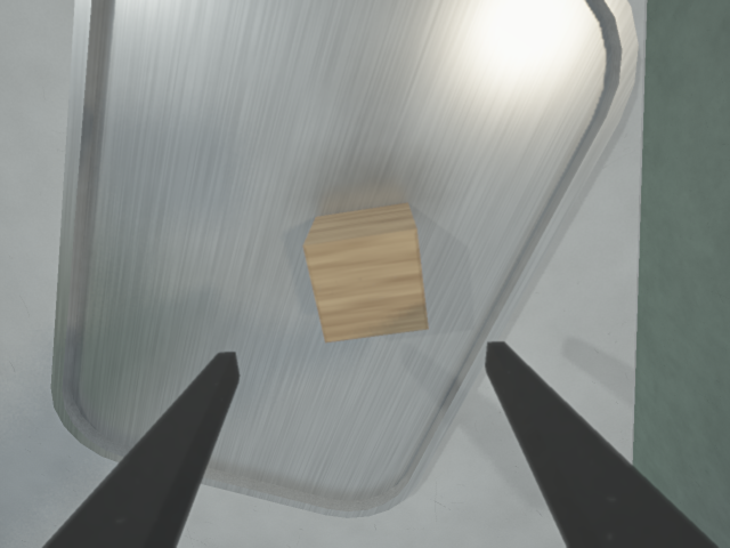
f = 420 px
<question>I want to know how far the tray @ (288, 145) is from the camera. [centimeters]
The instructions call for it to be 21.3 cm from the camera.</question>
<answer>17.3 cm</answer>
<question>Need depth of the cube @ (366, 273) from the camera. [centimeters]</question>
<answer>15 cm</answer>
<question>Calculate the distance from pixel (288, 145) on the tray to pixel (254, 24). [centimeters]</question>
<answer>4.4 cm</answer>
